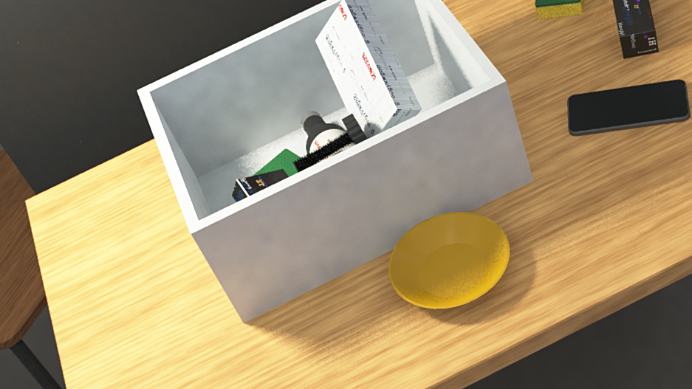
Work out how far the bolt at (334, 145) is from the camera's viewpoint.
4.8ft.

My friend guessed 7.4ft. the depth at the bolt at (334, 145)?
4.8ft.

